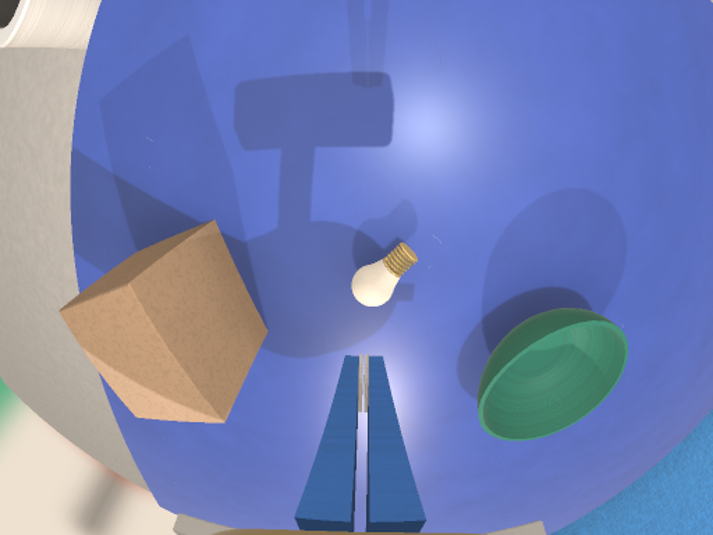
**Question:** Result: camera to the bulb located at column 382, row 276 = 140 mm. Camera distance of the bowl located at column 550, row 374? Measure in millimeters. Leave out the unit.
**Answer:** 176

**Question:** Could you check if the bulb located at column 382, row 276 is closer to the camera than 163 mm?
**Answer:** yes

